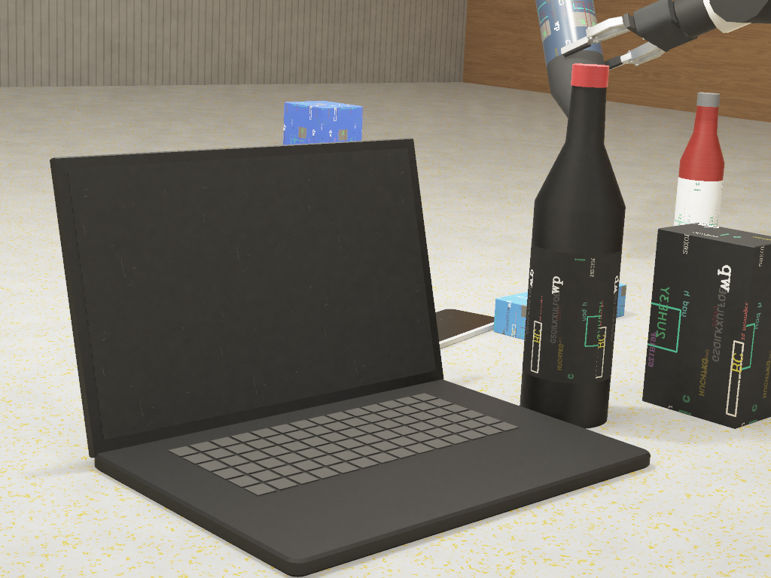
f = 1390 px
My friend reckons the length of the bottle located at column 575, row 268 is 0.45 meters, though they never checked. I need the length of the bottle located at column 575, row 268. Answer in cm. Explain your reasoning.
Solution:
Depth ≈ 114.5 cm
Endpoints: (562, 420), (591, 64)
Size in the image = √((591 - 562)² + (420 - 64)²) = 357 px
Real size = depth × size in the image / focal length = 114.5 × 357 / 1390 = 29.4 cm
